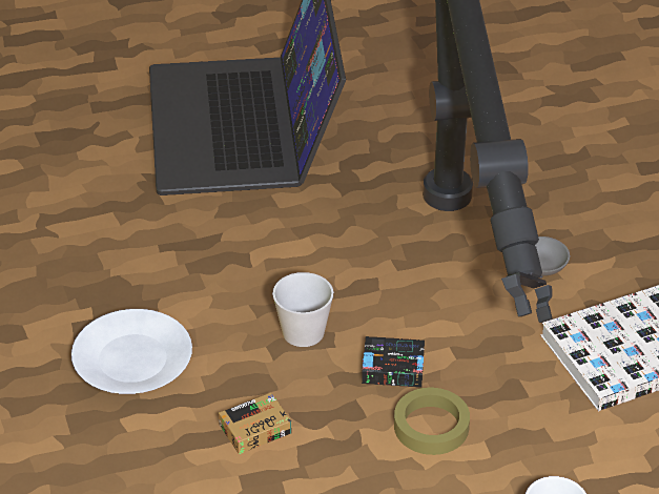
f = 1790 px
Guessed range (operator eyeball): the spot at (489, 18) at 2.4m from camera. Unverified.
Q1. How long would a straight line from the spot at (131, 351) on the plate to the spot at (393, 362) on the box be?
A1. around 0.38m

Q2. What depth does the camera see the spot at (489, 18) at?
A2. around 3.25m

